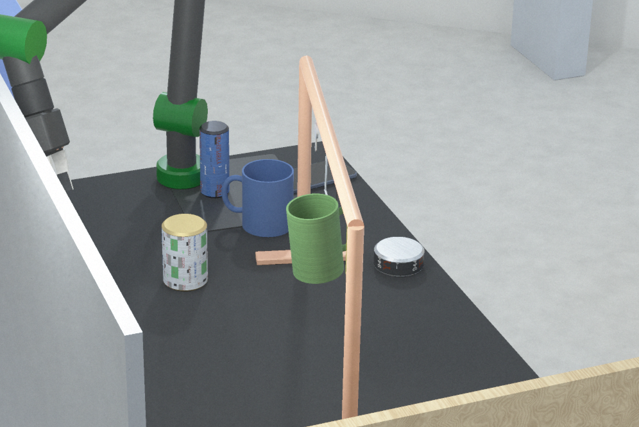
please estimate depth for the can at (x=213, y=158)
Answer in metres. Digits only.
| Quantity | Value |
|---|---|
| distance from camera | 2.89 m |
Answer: 2.89
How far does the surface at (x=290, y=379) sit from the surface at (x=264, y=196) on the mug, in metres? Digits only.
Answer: 0.43
